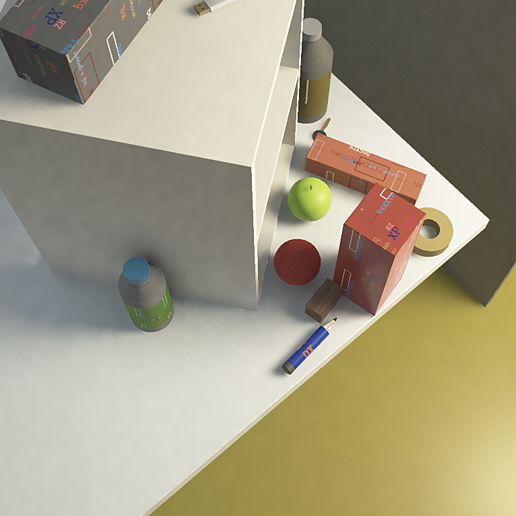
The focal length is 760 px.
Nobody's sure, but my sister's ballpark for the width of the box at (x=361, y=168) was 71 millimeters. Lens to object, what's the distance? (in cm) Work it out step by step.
Actual size ≈ 5.8 cm
Edge pixels: (357, 190), (371, 153)
Apparent size = √((371 - 357)² + (190 - 153)²) = 40 px
Depth = focal length · actual size / apparent size = 760 · 5.8 / 40 = 110.2 cm
